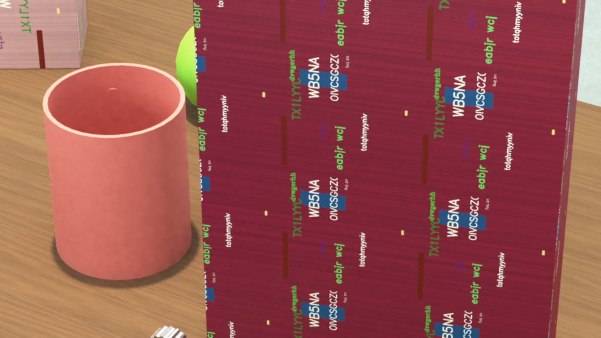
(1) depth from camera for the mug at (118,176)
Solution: 1209 mm
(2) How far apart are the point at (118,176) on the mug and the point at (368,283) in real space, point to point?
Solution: 202 mm
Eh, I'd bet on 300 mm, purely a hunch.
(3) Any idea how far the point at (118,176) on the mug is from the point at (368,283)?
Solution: 202 mm
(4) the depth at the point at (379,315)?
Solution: 1105 mm
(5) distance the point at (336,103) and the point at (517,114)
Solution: 99 mm
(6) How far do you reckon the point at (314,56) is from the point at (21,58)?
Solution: 508 mm
